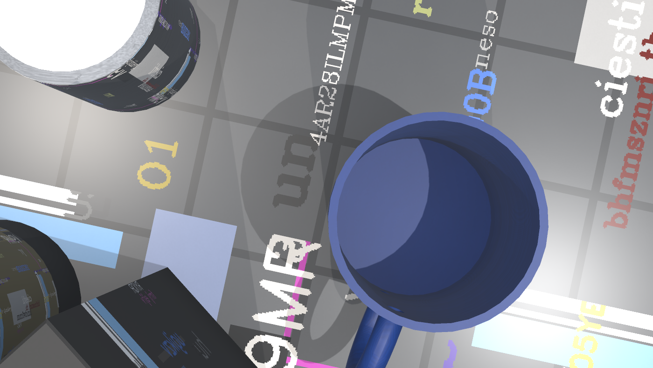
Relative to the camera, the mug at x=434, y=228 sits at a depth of 47.4 centimetres.
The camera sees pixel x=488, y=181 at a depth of 45.8 centimetres.
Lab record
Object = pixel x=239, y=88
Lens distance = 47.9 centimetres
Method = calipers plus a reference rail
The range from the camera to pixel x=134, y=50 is 36 centimetres.
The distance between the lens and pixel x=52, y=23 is 35.7 centimetres.
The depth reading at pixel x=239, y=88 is 47.9 centimetres.
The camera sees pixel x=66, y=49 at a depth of 35.7 centimetres.
